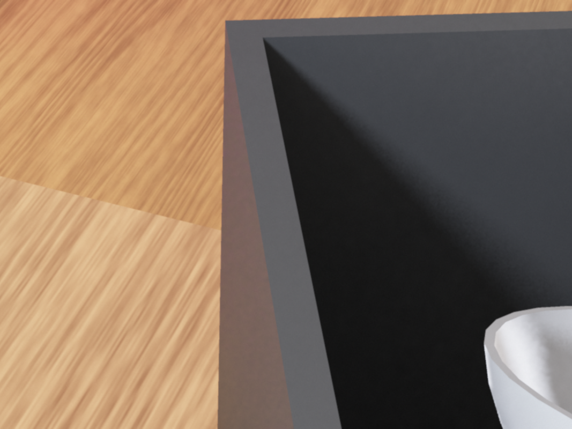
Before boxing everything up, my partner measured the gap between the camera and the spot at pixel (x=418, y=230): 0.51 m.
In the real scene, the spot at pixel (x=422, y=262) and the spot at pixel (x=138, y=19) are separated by 1.41 m, point to point.
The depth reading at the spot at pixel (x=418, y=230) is 0.51 m.
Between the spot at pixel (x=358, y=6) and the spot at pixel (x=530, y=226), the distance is 1.44 m.
